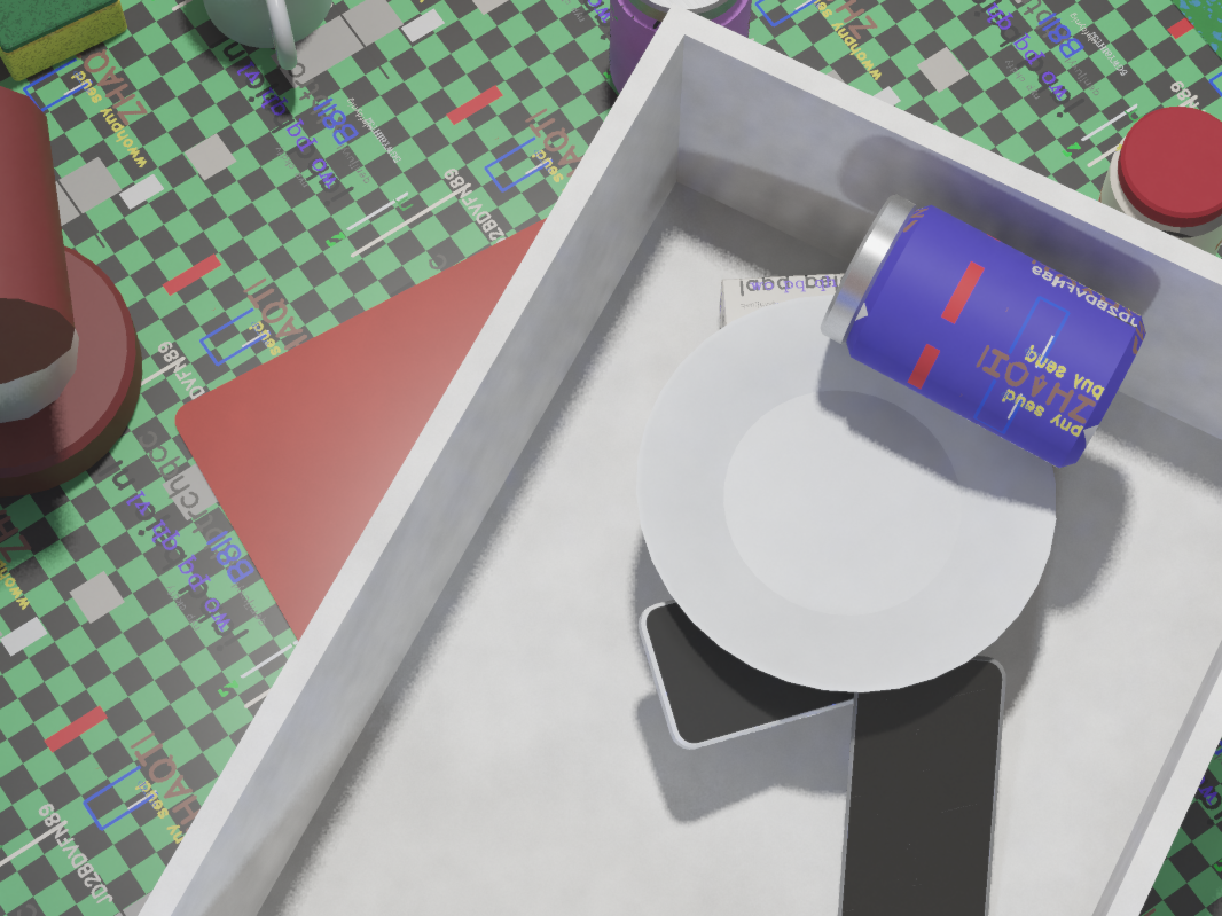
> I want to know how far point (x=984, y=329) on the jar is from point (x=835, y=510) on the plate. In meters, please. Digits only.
0.13
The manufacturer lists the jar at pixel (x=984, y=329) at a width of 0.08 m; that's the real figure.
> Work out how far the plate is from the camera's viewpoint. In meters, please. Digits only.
1.53
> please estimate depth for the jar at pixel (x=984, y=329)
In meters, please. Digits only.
1.47
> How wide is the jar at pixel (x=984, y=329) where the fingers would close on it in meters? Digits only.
0.08
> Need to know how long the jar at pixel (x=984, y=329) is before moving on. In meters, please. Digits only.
0.14
